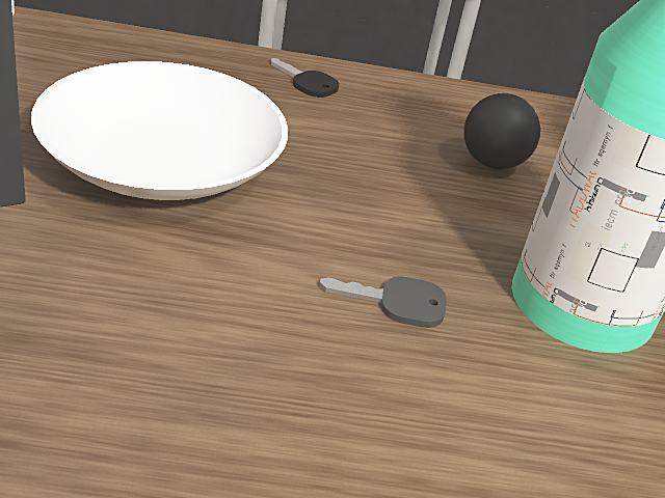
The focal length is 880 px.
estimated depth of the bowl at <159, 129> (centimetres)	44.7
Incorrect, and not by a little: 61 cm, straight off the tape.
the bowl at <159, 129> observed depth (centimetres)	61
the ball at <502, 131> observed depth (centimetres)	61
